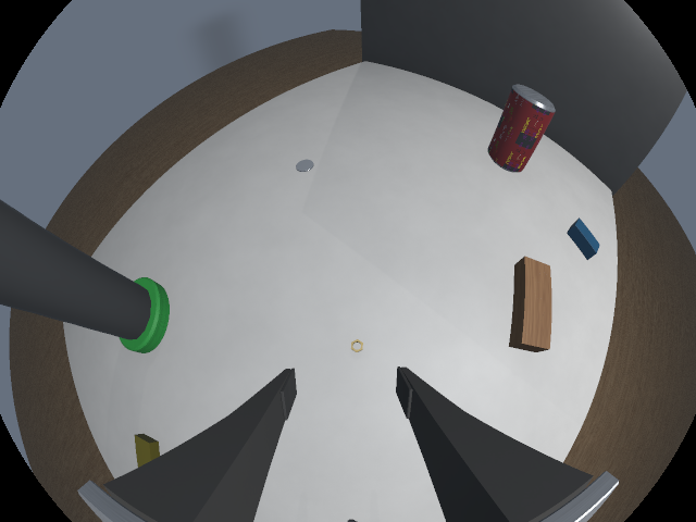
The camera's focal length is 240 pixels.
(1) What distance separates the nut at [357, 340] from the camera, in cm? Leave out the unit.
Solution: 18.7
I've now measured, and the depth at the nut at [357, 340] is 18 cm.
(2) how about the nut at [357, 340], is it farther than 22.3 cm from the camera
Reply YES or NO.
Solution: NO
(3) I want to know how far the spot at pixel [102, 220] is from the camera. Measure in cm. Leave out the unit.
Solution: 117
